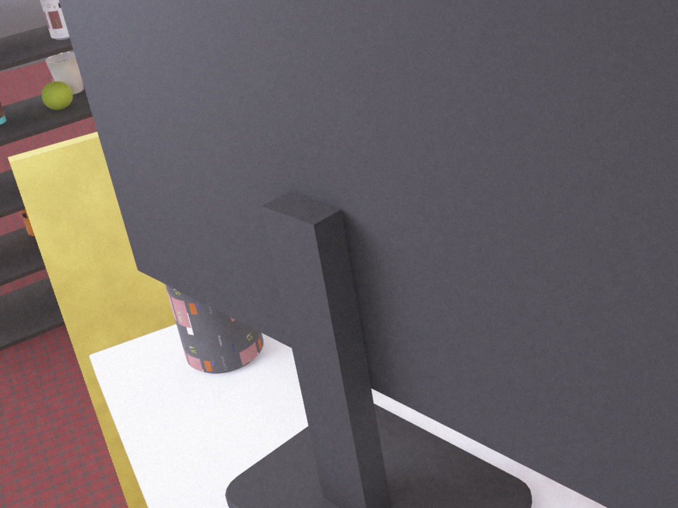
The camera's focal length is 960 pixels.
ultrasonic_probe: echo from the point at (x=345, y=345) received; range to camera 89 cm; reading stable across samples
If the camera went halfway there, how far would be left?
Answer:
44.5 cm
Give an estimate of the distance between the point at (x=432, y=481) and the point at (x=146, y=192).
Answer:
46.3 cm
